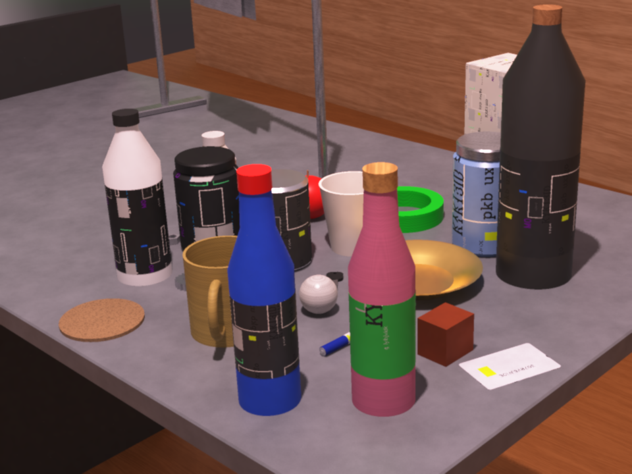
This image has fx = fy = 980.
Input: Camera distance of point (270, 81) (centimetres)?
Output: 566.1
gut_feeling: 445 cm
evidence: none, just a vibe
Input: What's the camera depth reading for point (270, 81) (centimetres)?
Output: 566.1
